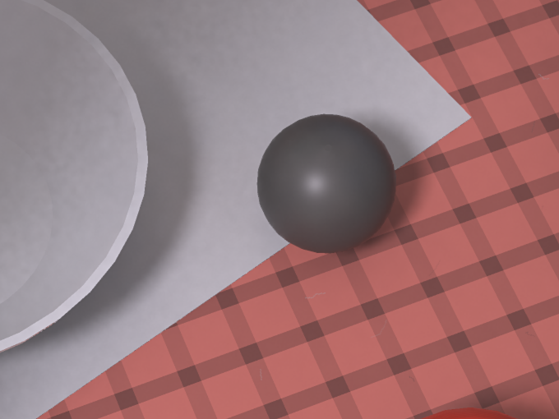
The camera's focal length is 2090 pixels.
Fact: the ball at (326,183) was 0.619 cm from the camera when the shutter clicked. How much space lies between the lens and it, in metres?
That 0.619 cm doesn't fit this picture. I'd estimate 0.619 m.

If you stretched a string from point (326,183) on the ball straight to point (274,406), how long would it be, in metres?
about 0.069 m

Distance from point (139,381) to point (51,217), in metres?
about 0.062 m

